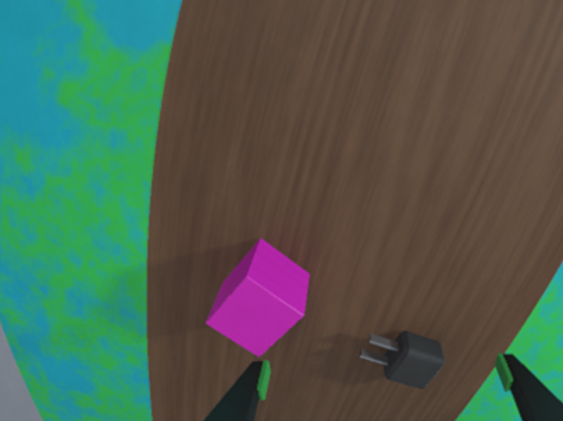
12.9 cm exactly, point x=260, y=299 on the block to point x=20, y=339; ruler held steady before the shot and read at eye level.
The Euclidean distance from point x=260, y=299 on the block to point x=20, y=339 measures 12.9 cm.
